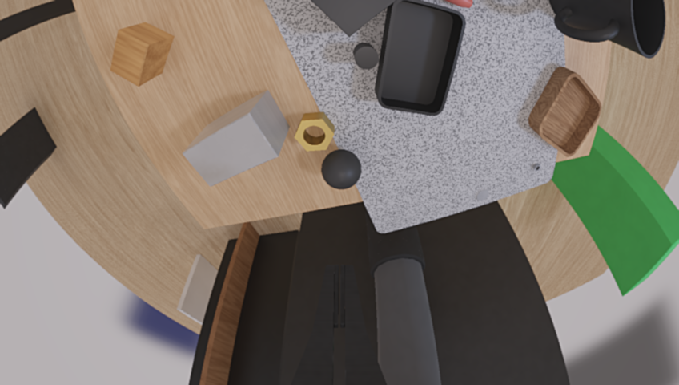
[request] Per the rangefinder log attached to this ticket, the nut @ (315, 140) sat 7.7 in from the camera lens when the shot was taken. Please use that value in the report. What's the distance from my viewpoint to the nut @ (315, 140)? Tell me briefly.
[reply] In camera coordinates, the nut @ (315, 140) has a depth of 7.7 in.
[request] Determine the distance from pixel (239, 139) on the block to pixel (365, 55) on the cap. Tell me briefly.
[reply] The distance from pixel (239, 139) on the block to pixel (365, 55) on the cap is 3.8 in.
